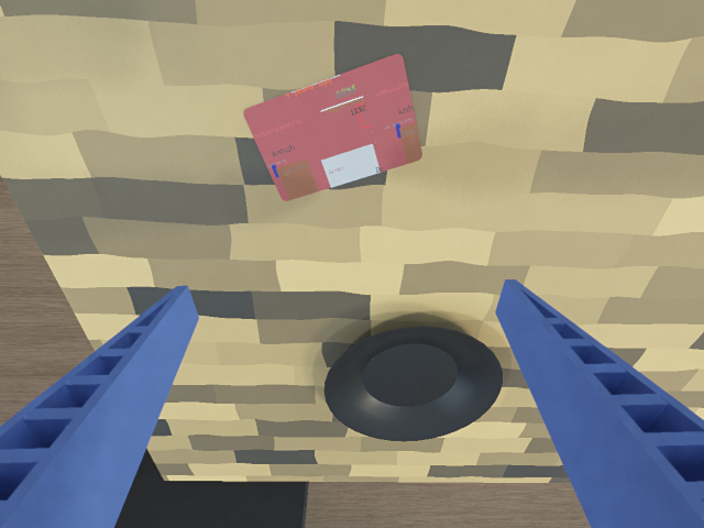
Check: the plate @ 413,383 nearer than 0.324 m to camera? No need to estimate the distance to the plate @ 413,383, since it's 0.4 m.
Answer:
Nope.
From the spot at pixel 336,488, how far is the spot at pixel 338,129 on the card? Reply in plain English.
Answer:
In the real scene, the spot at pixel 338,129 on the card and the spot at pixel 336,488 are separated by 2.657 m, point to point.
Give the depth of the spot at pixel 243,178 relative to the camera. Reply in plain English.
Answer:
In camera coordinates, the spot at pixel 243,178 has a depth of 0.272 m.
